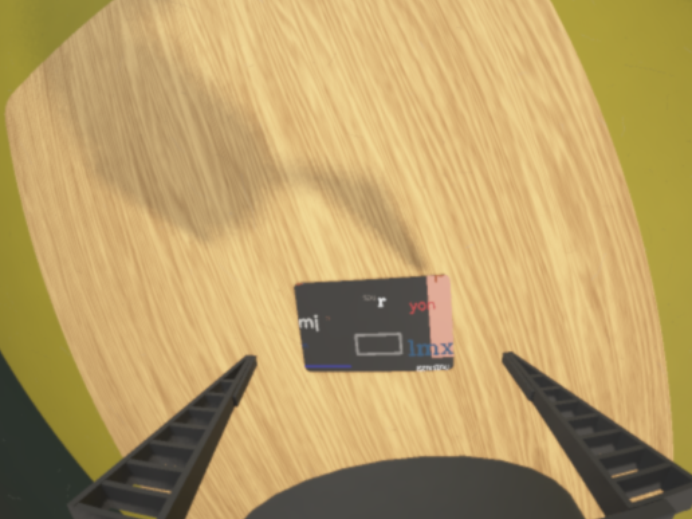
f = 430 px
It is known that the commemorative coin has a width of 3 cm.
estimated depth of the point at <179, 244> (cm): 25.3
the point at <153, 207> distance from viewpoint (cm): 25.3
